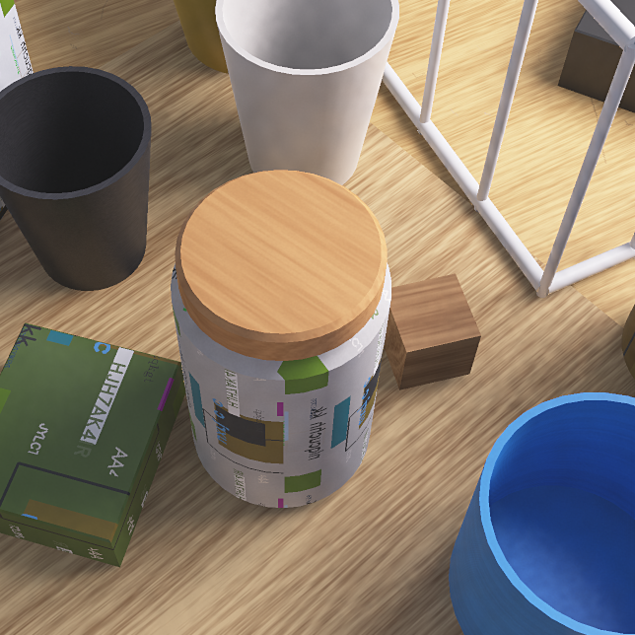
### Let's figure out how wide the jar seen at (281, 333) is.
In reality, the jar seen at (281, 333) is 6.9 centimeters wide.

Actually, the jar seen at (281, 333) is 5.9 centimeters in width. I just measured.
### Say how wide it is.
For the jar seen at (281, 333), the width is 5.9 centimeters.

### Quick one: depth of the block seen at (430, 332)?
Seen from the camera, the block seen at (430, 332) lies at a depth of 37.5 centimeters.

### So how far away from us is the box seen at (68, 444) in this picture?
The z-distance from the camera to the box seen at (68, 444) is 36 centimeters.

